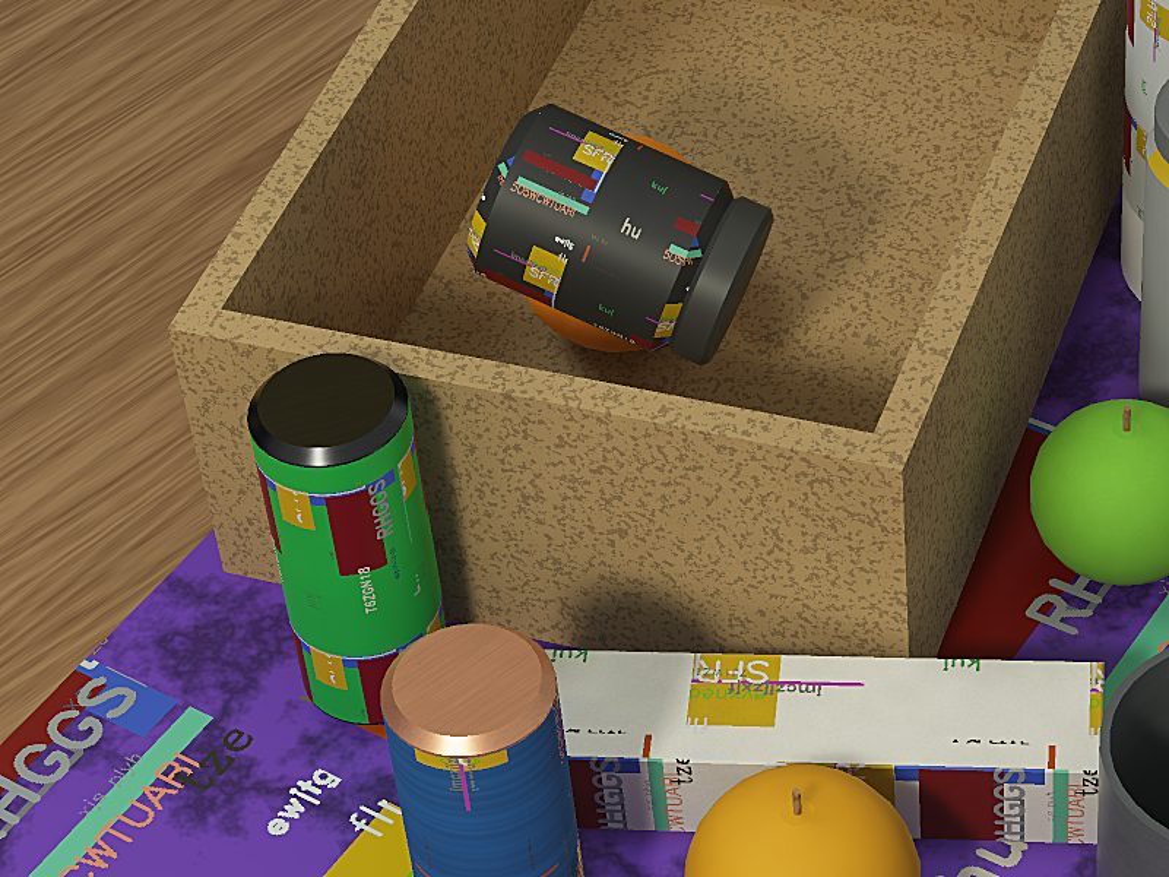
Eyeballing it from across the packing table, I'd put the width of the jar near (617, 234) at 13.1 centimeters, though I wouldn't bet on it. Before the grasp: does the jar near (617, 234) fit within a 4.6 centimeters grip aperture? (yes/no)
no
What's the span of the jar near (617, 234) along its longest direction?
About 9.7 centimeters.
